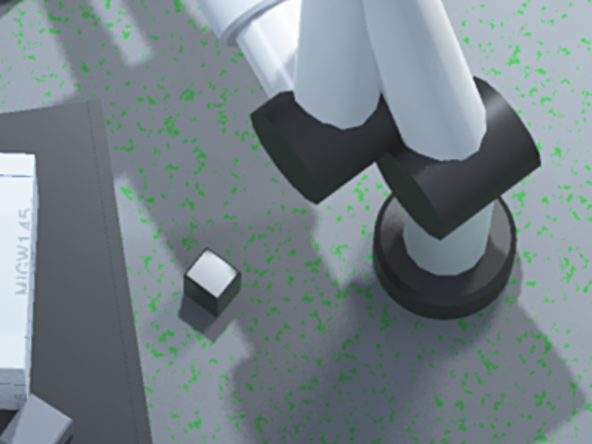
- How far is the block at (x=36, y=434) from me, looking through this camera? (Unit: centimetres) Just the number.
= 271
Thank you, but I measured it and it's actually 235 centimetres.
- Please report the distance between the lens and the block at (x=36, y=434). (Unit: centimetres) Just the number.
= 235
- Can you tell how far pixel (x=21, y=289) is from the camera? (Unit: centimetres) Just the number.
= 233
